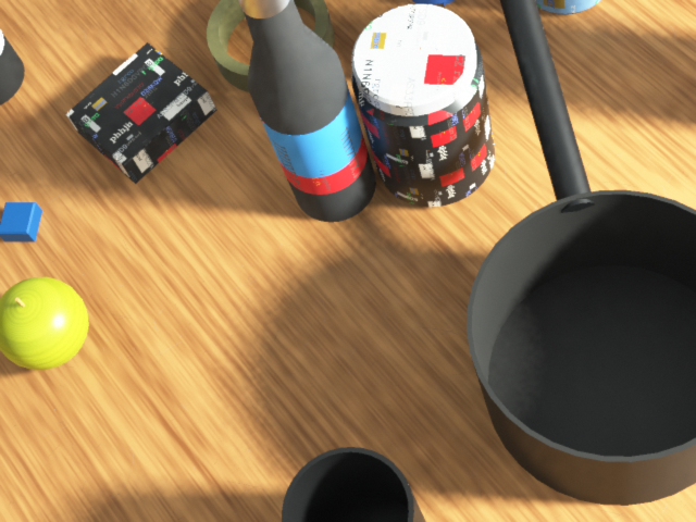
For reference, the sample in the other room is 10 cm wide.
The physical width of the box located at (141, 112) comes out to 9 cm.
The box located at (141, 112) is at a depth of 92 cm.
